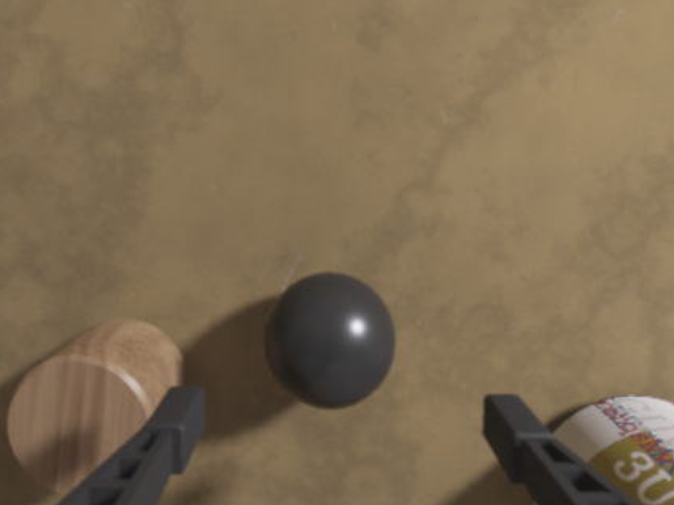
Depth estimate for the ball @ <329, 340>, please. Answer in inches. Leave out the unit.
4.7
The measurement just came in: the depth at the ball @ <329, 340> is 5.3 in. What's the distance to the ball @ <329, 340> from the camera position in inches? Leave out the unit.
5.3
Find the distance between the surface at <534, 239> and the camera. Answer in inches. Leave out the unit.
6.9
